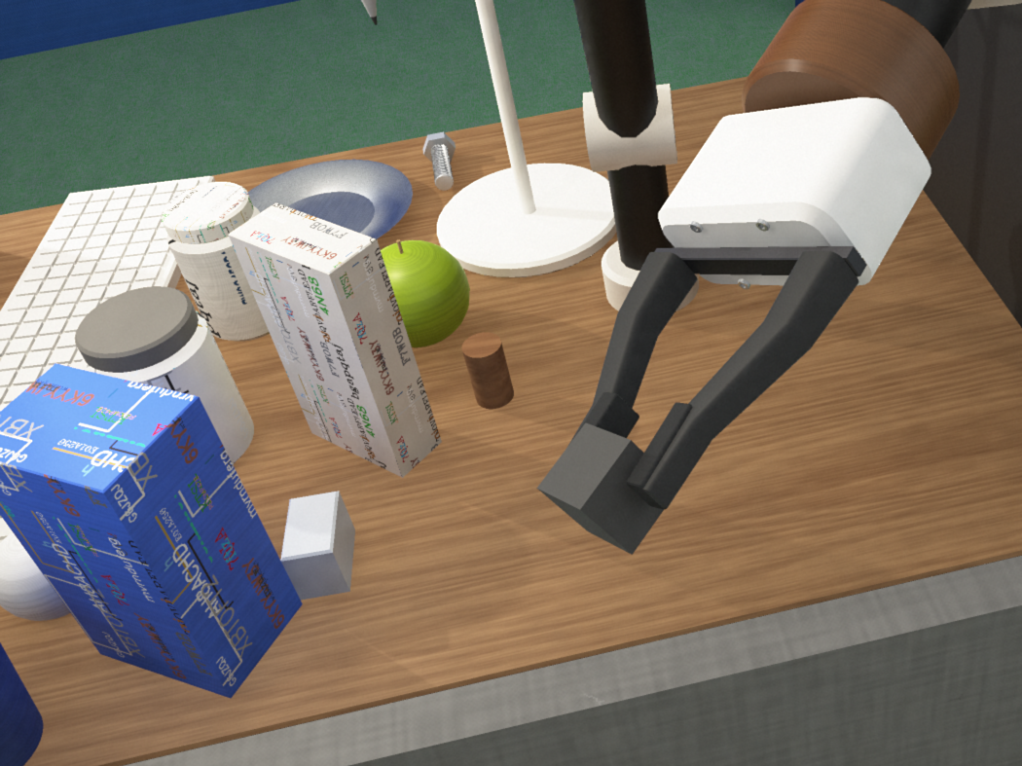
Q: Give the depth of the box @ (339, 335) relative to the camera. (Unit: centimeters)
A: 67 cm.
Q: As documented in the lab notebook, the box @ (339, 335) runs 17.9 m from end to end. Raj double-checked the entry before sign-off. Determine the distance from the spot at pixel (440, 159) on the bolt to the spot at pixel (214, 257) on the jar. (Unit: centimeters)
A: 25.1 cm.
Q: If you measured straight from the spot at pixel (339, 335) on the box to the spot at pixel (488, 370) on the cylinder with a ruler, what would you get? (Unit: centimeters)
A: 11.7 cm.
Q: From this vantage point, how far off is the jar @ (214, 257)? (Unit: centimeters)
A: 80.8 cm.
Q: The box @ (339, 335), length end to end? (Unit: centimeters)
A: I think there's been a mix-up: it looks like 17.9 cm, not 17.9 m.
